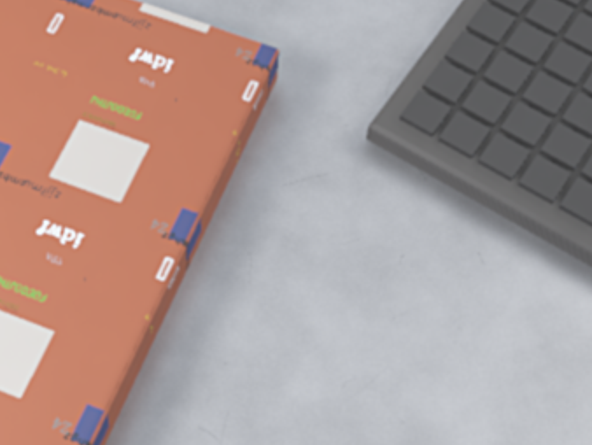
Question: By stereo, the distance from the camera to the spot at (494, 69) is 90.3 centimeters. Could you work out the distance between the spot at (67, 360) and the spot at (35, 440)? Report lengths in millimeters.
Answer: 47mm

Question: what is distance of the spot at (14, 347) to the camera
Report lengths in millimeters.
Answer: 792mm

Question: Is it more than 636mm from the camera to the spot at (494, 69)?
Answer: Yes

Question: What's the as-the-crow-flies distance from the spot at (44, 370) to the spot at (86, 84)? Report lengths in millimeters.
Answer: 181mm

